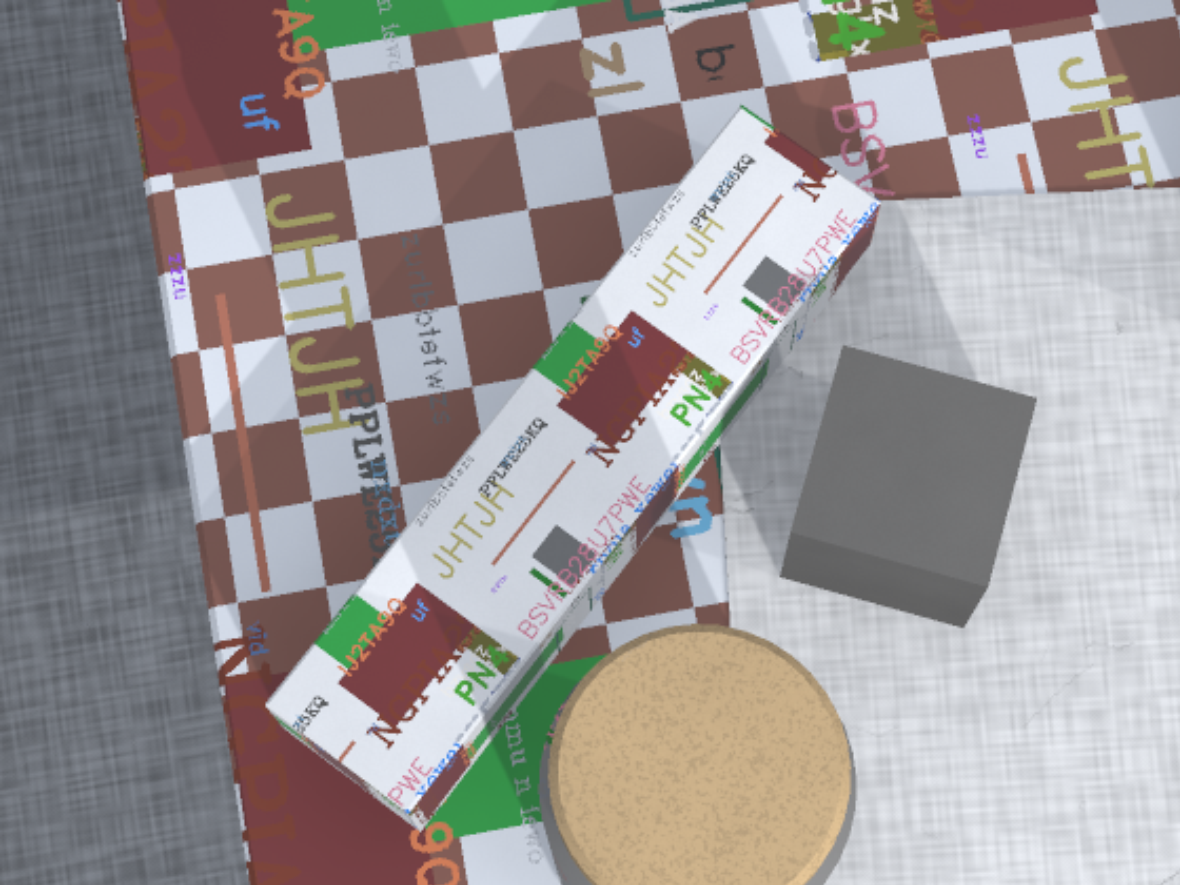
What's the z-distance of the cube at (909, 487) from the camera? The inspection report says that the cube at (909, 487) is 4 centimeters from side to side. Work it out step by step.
Actual span ~ 4.0 cm (as stated)
Edges: (811, 461), (1007, 514)
Span in the image = sqrt((1007 - 811)**2 + (514 - 461)**2) = 203 px
Focal length ~ 2600 px
Depth = focal length * actual span / span in the image = 2600 * 4.0 / 203 = 51.2 cm
